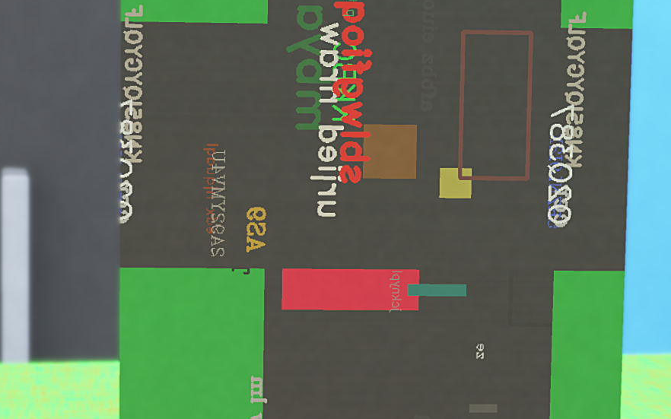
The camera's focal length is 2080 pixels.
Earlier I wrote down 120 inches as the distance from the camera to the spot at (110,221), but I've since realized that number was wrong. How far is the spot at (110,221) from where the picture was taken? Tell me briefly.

I'd estimate 140 inches.

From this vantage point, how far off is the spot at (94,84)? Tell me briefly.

The spot at (94,84) sits about 139 inches away.

